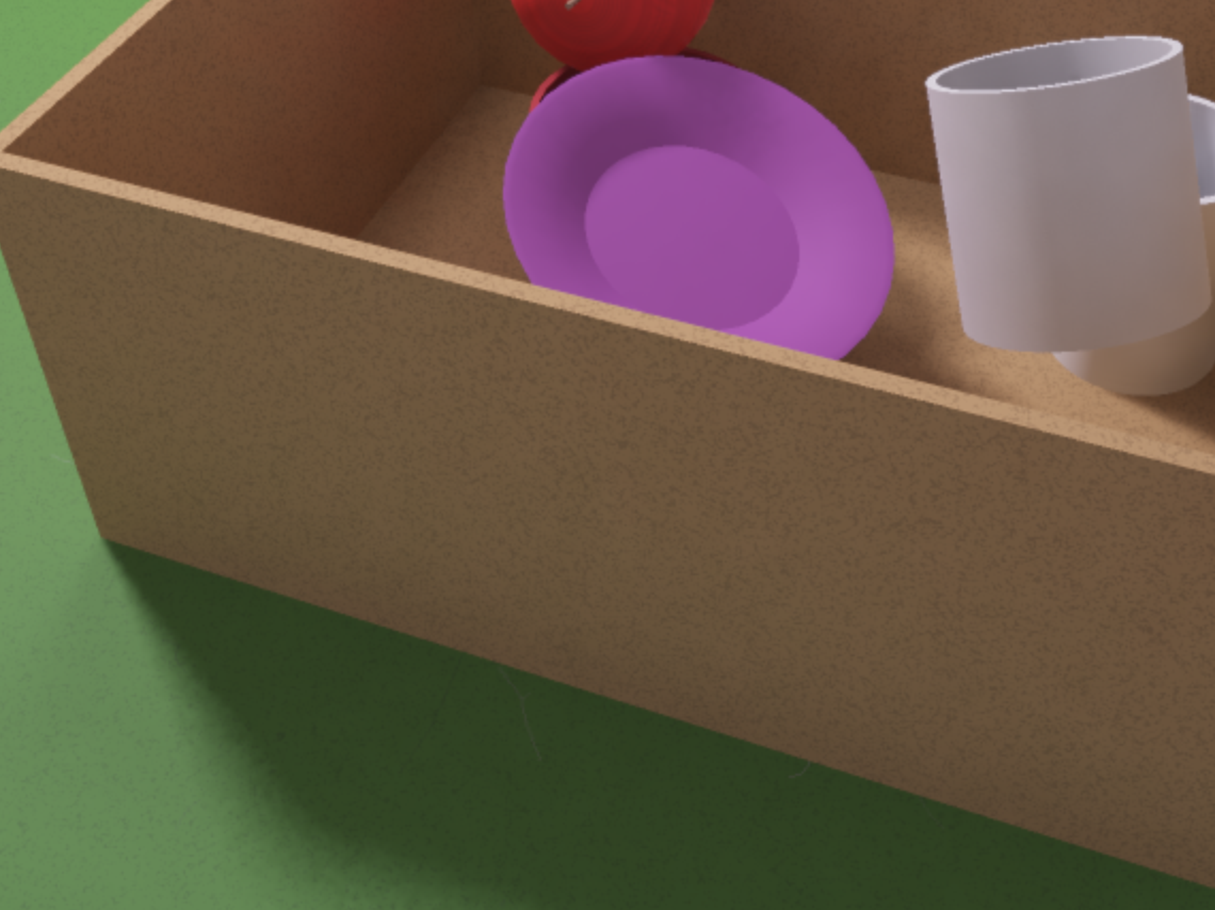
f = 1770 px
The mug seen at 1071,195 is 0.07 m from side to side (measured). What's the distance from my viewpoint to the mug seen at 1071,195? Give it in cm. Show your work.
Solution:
Actual span ≈ 7.0 cm, as given
Opposite edges: (947, 214), (1196, 178)
Apparent span = sqrt((1196 - 947)^2 + (214 - 178)^2) = 252 px
Distance = focal length * actual span / apparent span = 1770 * 7.0 / 252 = 49.2 cm
